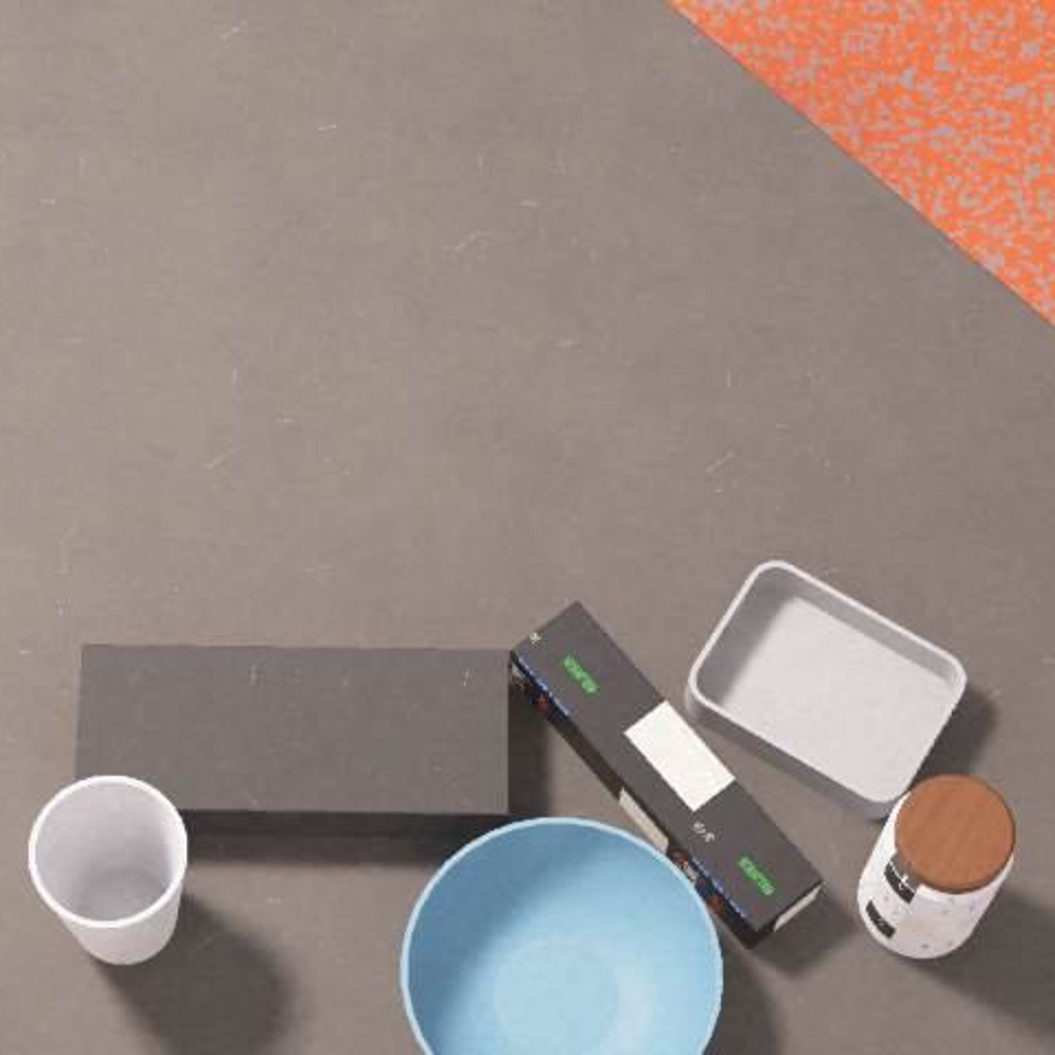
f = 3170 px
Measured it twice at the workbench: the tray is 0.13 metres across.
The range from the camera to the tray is 1.71 metres.
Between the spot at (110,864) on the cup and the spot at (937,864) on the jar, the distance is 0.43 metres.
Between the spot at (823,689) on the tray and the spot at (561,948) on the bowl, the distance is 0.2 metres.
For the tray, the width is 0.13 metres.
